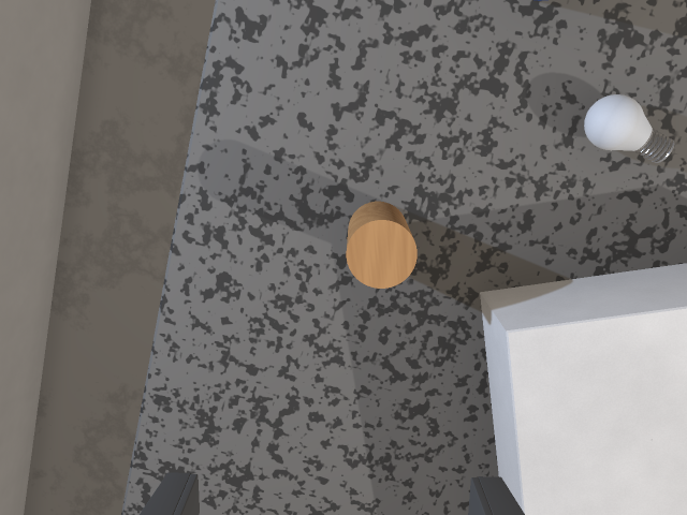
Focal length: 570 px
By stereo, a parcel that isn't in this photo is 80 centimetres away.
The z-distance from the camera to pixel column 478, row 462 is 35 centimetres.
